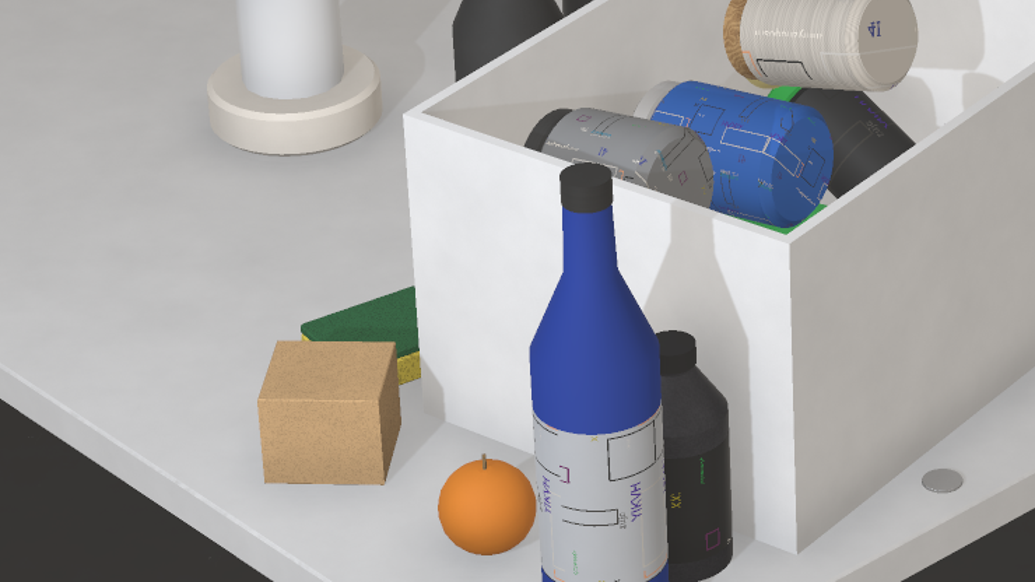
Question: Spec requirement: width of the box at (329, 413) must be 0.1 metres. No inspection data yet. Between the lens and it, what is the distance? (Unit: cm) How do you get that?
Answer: Real span ~ 9.1 cm
Endpoints: (259, 411), (400, 413)
Apparent span = sqrt((400 - 259)**2 + (413 - 411)**2) = 141 px
Focal length ~ 4300 px
Depth = focal length * real span / apparent span = 4300 * 9.1 / 141 = 277.5 cm
